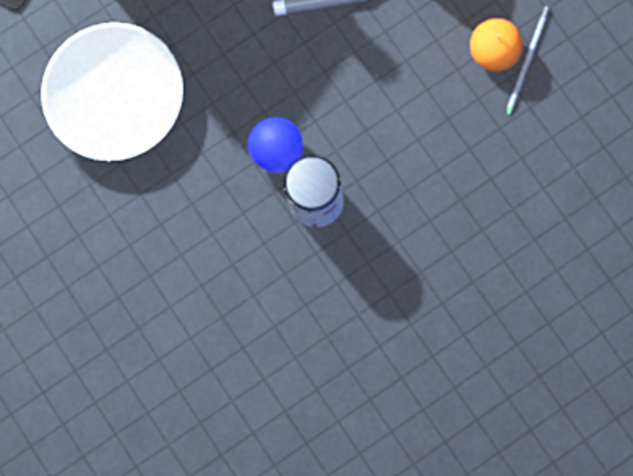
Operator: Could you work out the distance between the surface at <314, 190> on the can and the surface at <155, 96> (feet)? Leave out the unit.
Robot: 0.9
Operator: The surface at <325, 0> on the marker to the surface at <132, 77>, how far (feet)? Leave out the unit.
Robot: 0.9
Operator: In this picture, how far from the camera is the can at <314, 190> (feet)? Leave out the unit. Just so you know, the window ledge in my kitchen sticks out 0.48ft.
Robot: 5.4
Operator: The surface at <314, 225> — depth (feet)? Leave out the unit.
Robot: 5.8
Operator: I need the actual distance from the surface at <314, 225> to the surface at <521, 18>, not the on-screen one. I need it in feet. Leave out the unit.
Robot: 1.2
